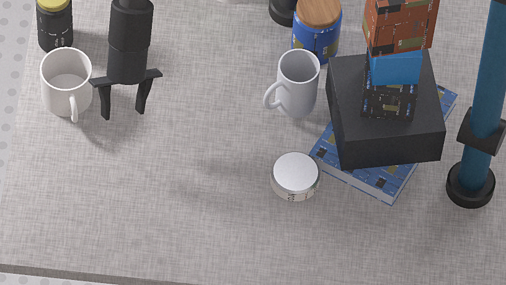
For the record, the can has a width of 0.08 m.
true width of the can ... 0.08 m.
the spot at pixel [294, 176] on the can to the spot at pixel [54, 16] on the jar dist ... 0.48 m.
